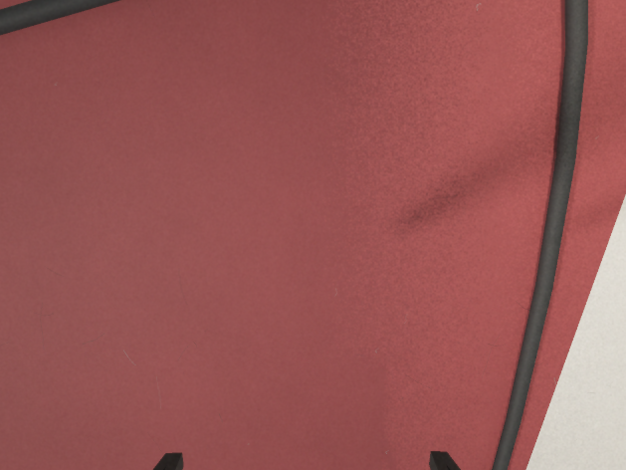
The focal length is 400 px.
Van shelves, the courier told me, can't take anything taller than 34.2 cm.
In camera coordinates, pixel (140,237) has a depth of 15 cm.
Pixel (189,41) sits 12.8 cm from the camera.
